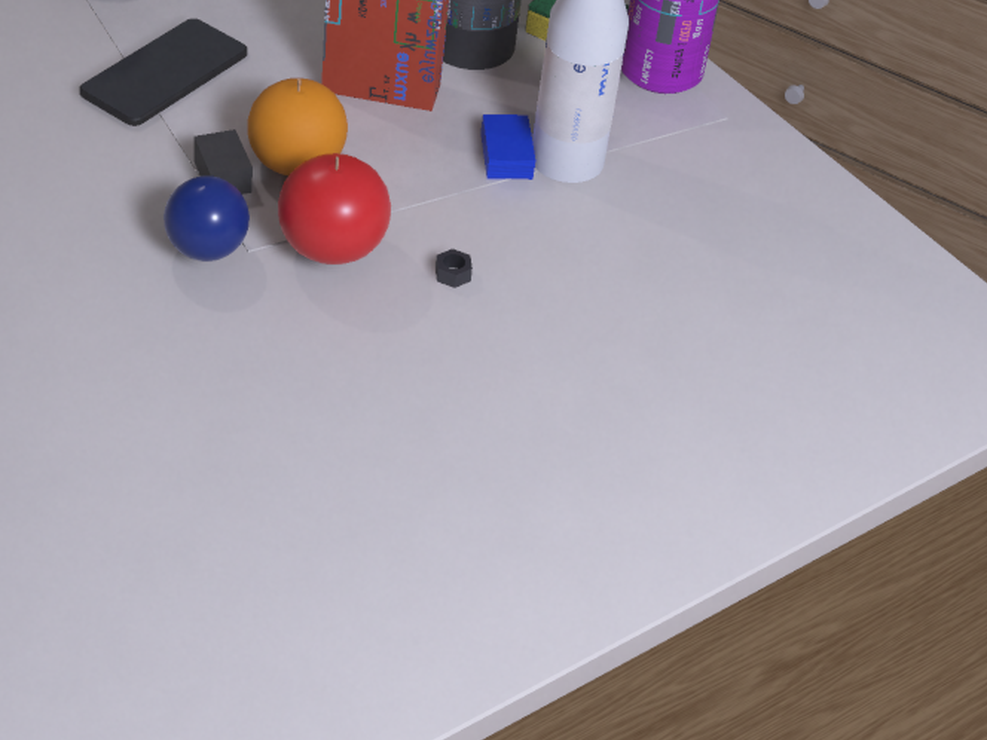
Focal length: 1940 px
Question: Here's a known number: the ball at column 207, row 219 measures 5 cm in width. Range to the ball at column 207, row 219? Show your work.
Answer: Actual size = 5.0 cm (from the question)
Endpoints: (176, 188), (235, 247)
Apparent size = sqrt((235 - 176)^2 + (247 - 188)^2) = 83 px
Distance = focal length * actual size / apparent size = 1940 * 5.0 / 83 = 116.9 cm
